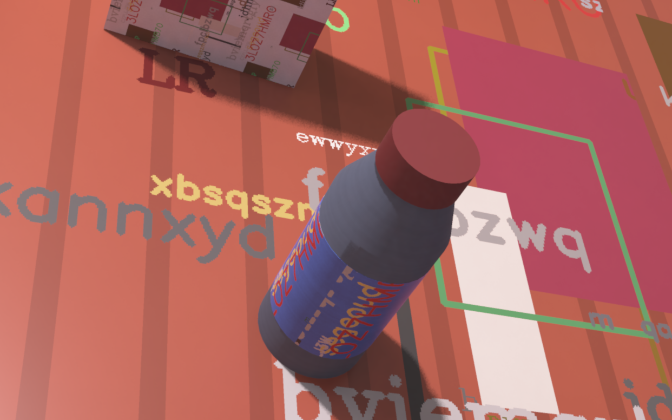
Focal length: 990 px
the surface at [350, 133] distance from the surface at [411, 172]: 16.5 centimetres
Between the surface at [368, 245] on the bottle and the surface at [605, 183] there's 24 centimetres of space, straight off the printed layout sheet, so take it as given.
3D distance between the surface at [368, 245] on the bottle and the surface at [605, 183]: 24 centimetres
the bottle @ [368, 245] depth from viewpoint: 31.8 centimetres
